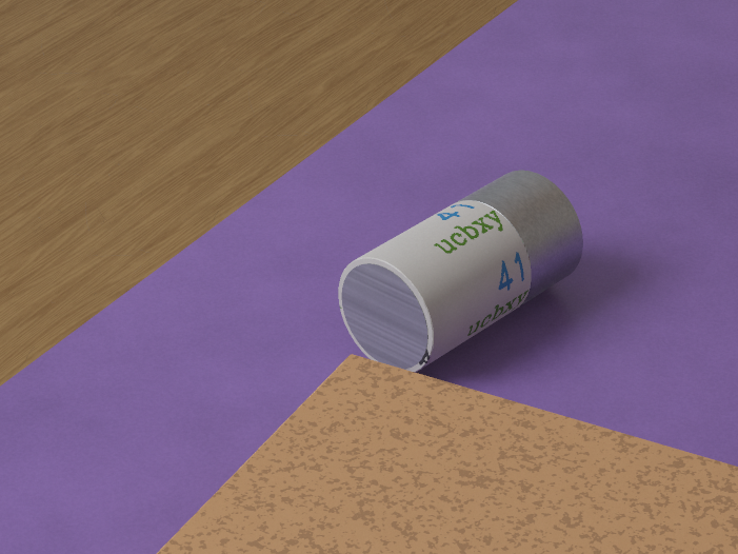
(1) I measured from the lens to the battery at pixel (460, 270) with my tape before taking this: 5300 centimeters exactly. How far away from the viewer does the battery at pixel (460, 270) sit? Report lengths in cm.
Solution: 5300 centimeters can't be right. It looks like about 43.5 centimeters.
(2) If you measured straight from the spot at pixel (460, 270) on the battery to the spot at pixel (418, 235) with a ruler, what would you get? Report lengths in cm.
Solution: 1.2 centimeters.
